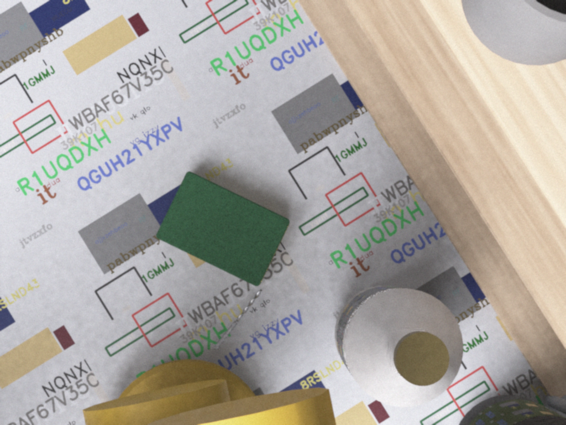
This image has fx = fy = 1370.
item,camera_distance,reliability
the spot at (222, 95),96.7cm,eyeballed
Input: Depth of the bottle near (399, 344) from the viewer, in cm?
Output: 77cm
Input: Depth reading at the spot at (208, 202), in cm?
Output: 103.8cm
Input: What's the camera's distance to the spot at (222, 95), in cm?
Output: 107.4cm
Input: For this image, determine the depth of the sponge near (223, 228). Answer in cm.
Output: 103.7cm
